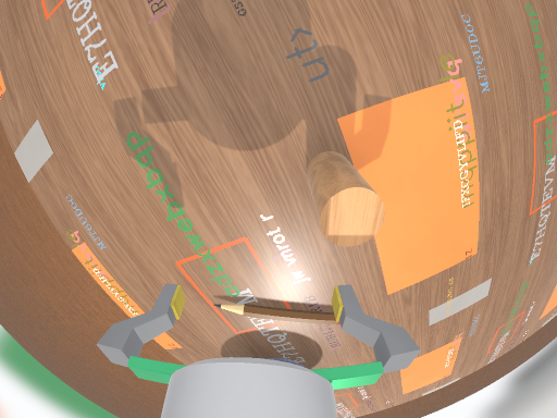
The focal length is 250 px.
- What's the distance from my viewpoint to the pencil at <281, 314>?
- The pencil at <281, 314> has a depth from the camera of 18.8 cm.
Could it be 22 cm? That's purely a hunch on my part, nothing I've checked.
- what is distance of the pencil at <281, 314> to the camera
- The z-distance from the camera to the pencil at <281, 314> is 18.8 cm.
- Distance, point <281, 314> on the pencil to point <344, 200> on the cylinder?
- The segment joining point <281, 314> on the pencil and point <344, 200> on the cylinder has a length of 13 cm.
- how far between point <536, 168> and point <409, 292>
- Between point <536, 168> and point <409, 292>, the distance is 16.4 cm.
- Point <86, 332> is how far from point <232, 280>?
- The distance from point <232, 280> to point <86, 332> is 205.6 cm.
